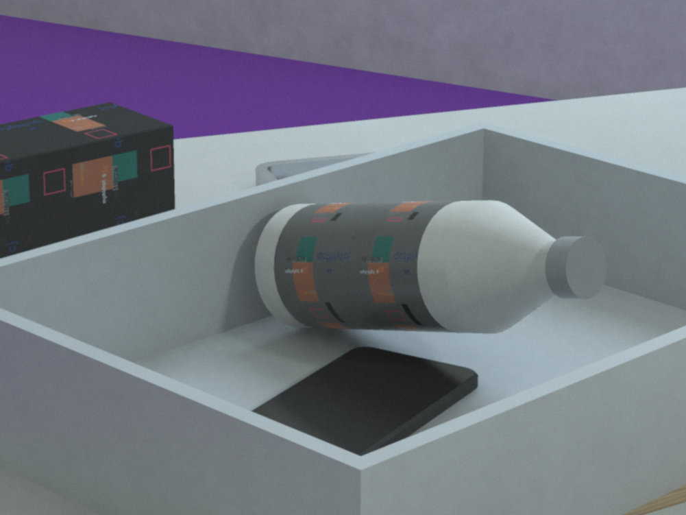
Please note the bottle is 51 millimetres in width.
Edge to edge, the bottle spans 51 millimetres.
